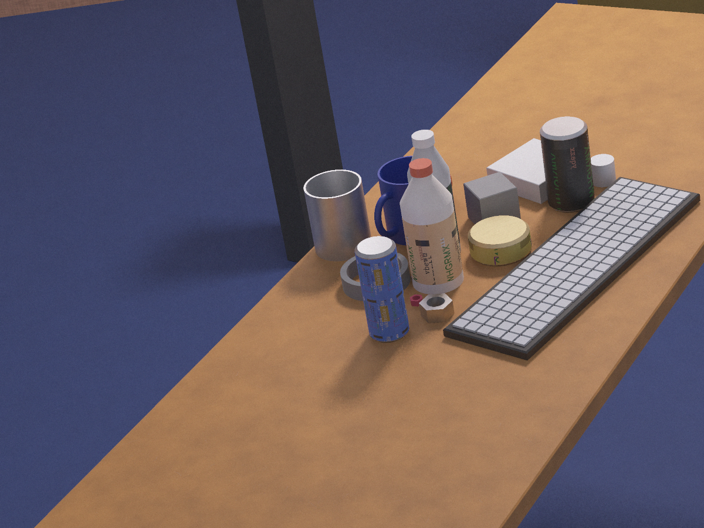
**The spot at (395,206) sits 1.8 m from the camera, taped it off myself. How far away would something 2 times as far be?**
That comes to 3.6 m.

